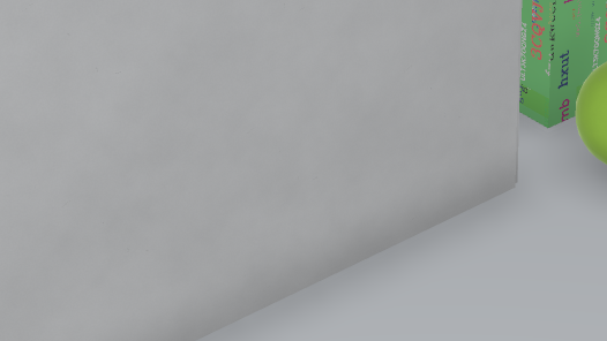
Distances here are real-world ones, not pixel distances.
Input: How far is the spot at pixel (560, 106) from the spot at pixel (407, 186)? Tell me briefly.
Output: Roughly 172 mm.
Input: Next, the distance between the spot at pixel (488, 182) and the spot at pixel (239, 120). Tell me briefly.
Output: Around 209 mm.
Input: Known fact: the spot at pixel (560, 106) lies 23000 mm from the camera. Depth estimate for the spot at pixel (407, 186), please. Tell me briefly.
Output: That's 747 mm.
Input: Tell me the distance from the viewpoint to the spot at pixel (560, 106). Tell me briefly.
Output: 23000 mm can't be right. It looks like about 861 mm.
